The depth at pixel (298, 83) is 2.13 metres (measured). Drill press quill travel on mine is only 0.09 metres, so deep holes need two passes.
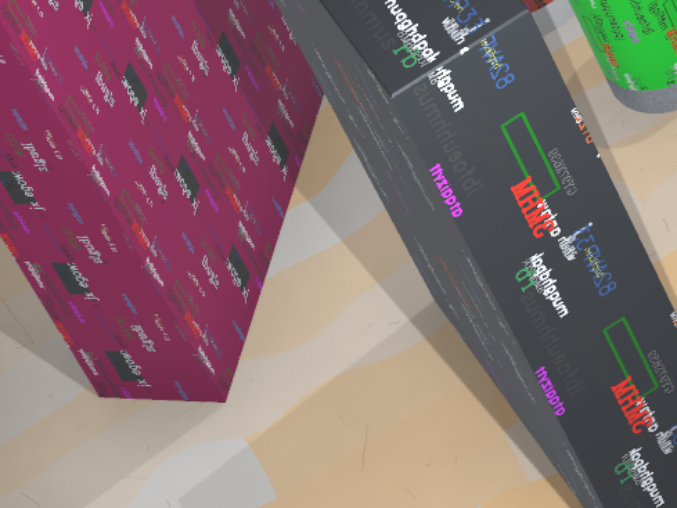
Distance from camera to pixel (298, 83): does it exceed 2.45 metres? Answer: no
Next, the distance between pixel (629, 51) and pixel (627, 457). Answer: 0.2 metres
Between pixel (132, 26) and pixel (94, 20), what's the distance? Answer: 0.03 metres
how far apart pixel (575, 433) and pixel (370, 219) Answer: 0.23 metres
